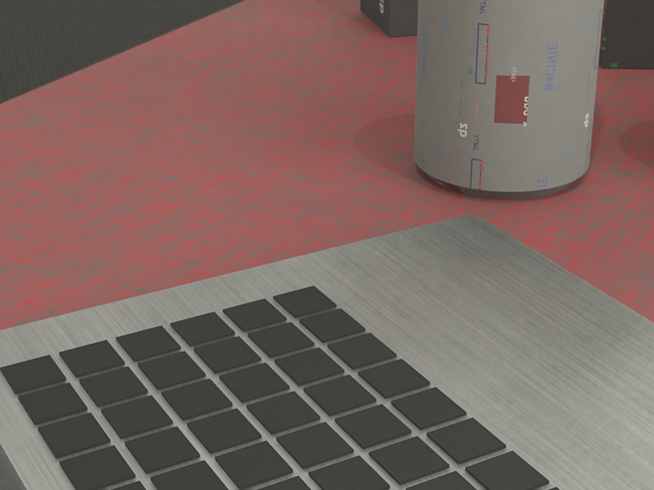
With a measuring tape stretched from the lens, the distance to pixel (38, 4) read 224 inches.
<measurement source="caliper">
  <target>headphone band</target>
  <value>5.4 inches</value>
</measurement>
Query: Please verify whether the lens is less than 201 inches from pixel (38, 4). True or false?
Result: False.
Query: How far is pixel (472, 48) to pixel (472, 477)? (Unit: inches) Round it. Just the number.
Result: 11
